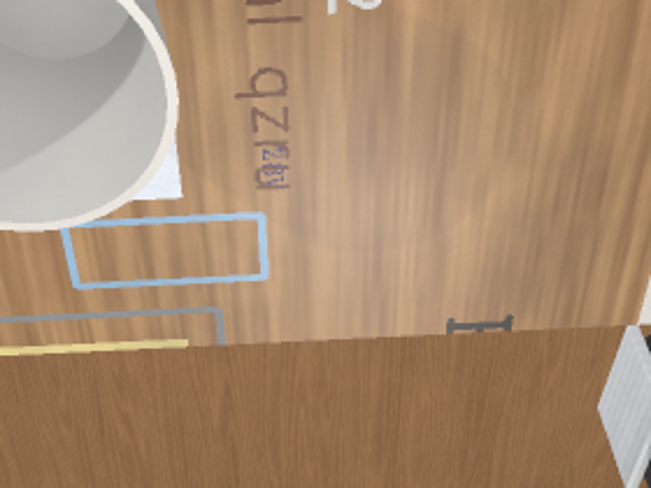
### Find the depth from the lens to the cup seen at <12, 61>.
13 inches

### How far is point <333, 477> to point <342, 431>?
5.5 inches

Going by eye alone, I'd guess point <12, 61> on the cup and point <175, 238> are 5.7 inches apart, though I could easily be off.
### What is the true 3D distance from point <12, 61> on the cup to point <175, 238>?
3.9 inches

